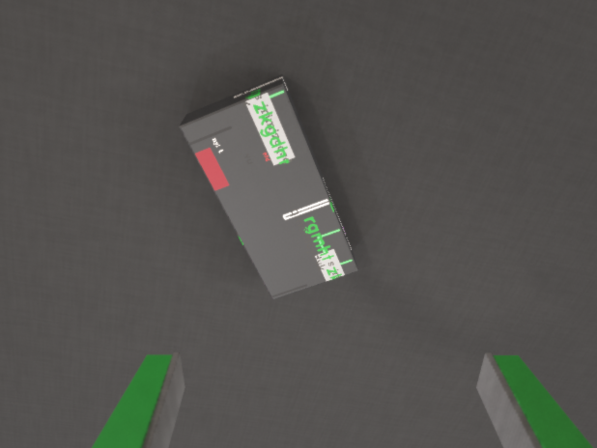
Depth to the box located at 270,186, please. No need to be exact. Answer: 8in
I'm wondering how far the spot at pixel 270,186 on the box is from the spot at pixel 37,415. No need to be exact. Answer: 9in
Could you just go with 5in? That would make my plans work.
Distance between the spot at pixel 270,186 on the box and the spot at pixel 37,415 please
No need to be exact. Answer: 9in
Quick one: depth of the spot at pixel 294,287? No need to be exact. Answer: 9in
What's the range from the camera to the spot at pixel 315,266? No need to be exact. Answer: 9in
